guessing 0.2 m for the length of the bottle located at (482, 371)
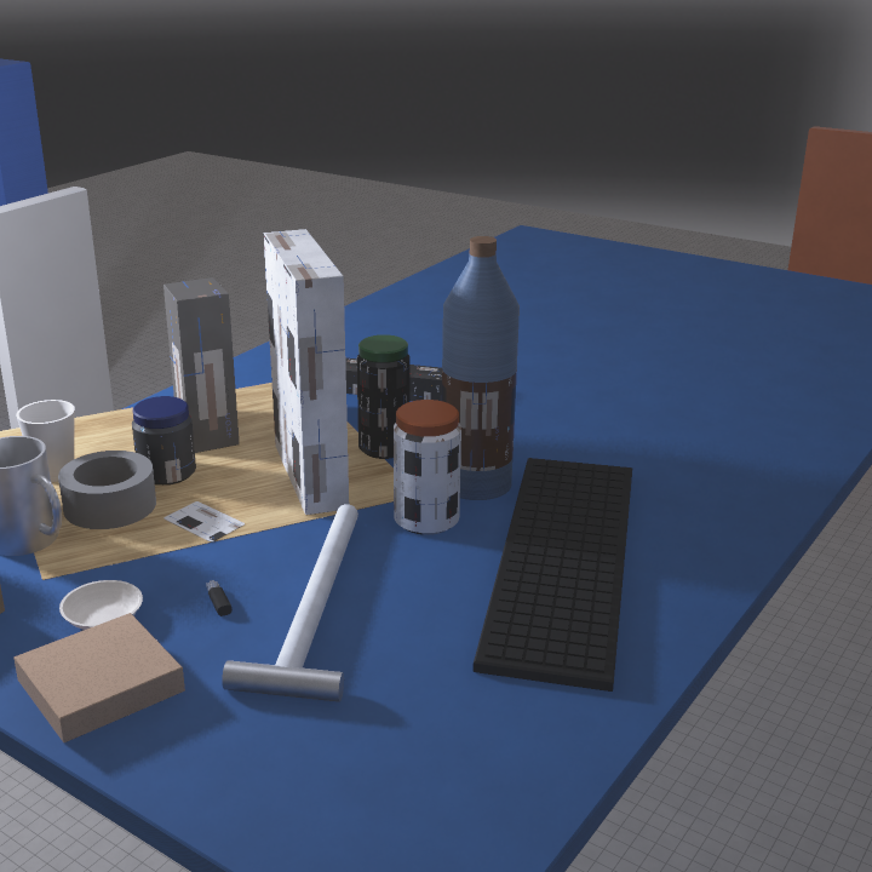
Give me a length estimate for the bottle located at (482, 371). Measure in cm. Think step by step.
Depth ≈ 133.9 cm
Endpoints: (475, 499), (483, 237)
Apparent size = sqrt((483 - 475)^2 + (499 - 237)^2) = 262 px
Focal length ≈ 1150 px
True size = depth * apparent size / focal length = 133.9 * 262 / 1150 = 30.5 cm
